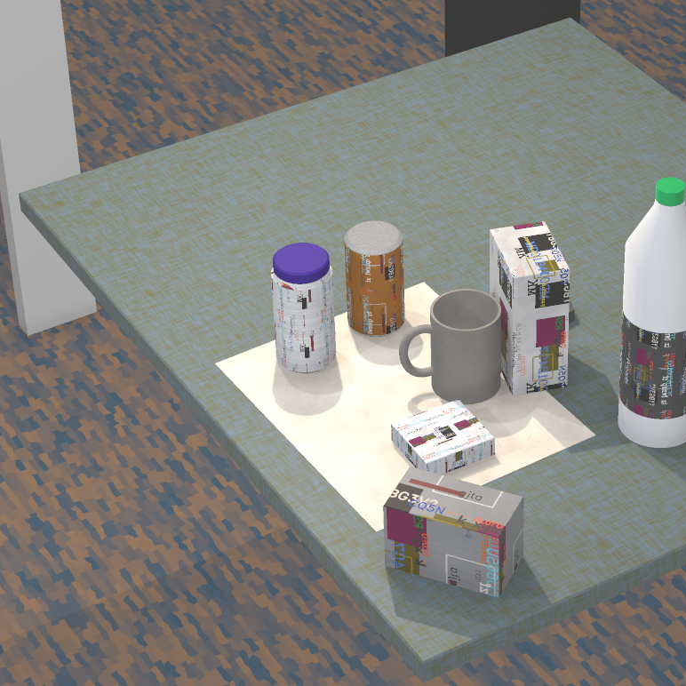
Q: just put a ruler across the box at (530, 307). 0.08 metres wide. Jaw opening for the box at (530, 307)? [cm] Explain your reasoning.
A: Actual size ≈ 8.0 cm (from the question)
There's nothing to calculate: the width is 8.0 cm.
